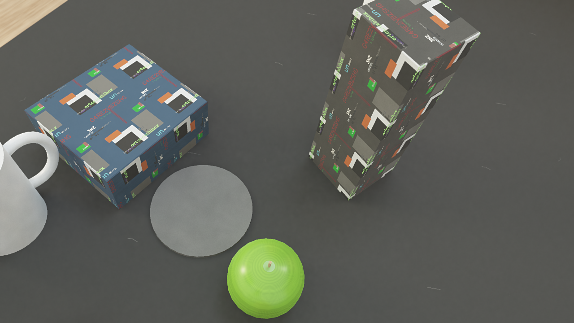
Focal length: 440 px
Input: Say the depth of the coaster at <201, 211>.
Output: Approx. 45.4 cm.
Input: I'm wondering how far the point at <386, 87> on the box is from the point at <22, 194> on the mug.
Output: Approx. 32.3 cm.
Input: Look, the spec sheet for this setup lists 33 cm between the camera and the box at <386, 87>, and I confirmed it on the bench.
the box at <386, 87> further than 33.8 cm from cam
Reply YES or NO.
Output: NO.
